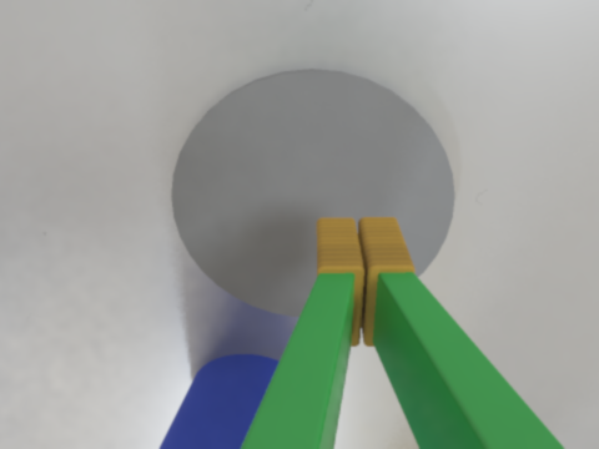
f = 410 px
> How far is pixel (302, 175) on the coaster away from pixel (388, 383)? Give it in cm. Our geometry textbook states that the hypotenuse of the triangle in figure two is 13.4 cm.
The vector from pixel (302, 175) on the coaster to pixel (388, 383) has a length of 11.7 cm.
